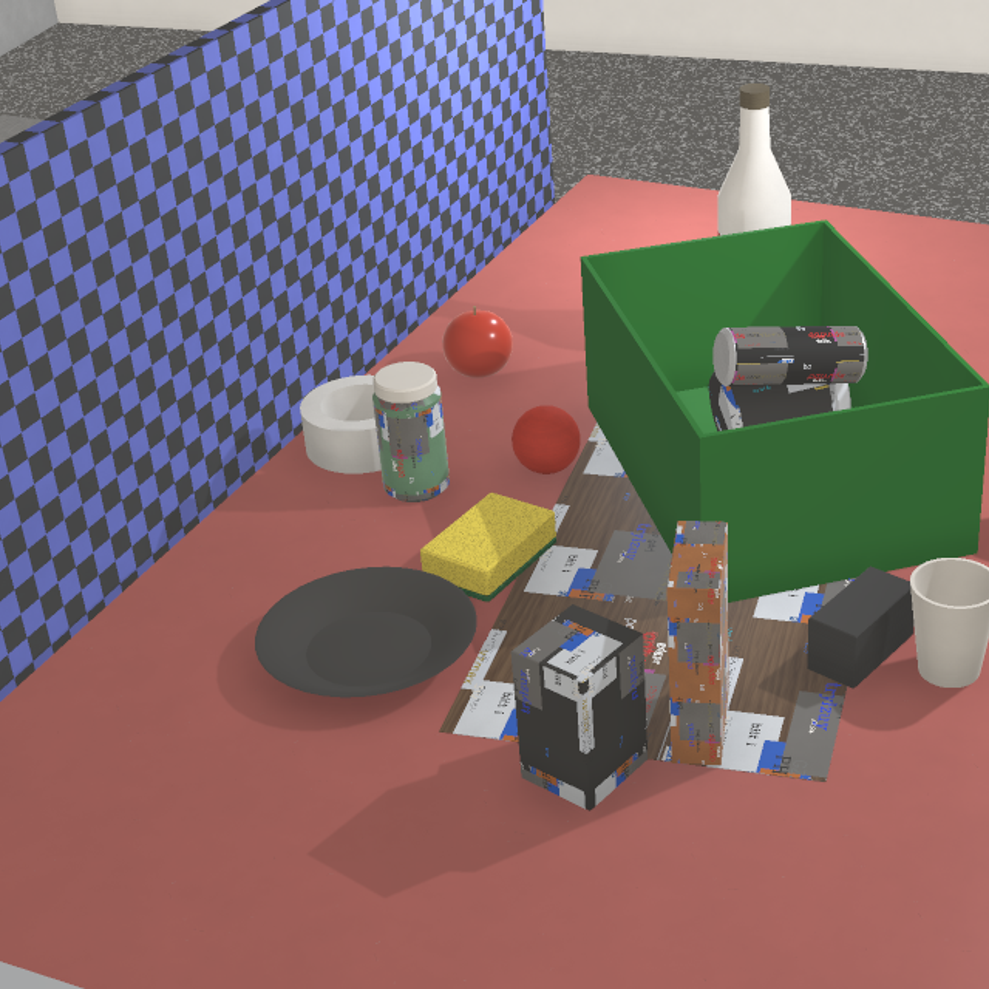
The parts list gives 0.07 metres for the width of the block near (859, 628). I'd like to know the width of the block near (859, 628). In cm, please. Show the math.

True span ≈ 7.0 cm (given)
Answer: 7.0 cm
